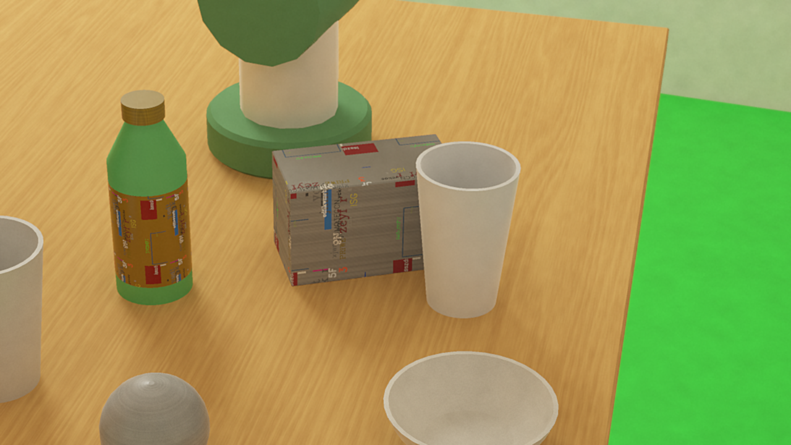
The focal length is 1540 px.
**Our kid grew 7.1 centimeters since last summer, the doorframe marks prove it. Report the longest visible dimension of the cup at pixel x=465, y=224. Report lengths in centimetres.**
12.5 centimeters

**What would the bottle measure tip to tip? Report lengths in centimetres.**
15.8 centimeters

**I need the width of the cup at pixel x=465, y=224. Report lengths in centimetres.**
6.2 centimeters

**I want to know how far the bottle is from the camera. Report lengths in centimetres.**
107.1 centimeters

